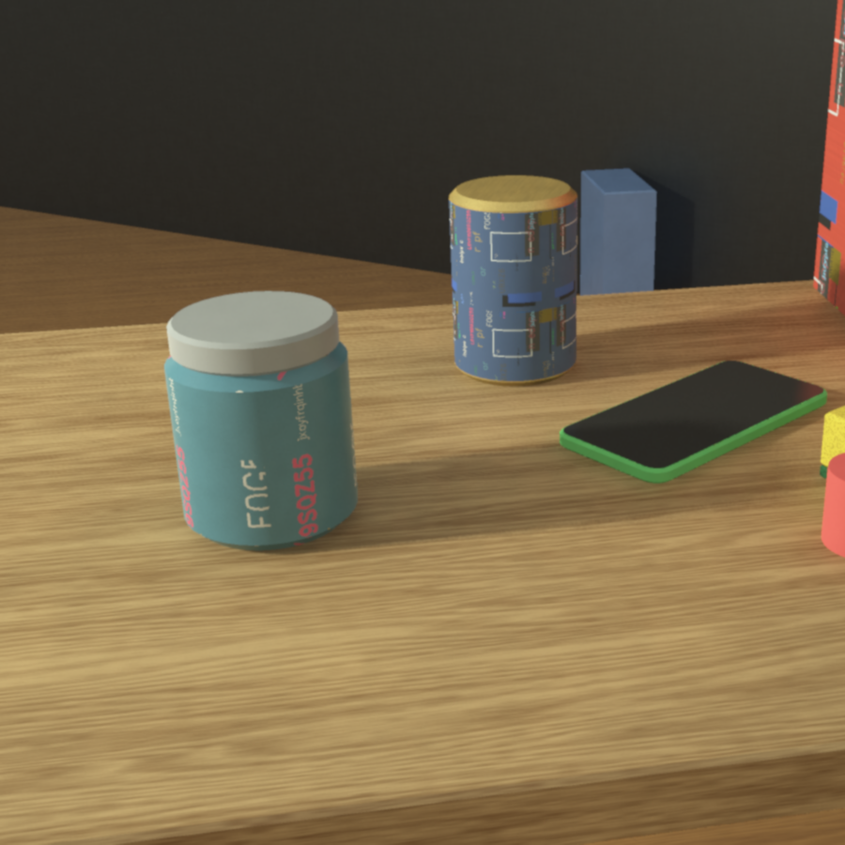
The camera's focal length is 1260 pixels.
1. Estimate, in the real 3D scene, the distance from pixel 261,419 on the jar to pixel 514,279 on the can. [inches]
8.7 in
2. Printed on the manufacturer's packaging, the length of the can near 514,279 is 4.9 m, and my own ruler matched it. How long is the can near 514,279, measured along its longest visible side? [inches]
That 4.9 m doesn't fit this picture. I'd estimate 4.9 in.
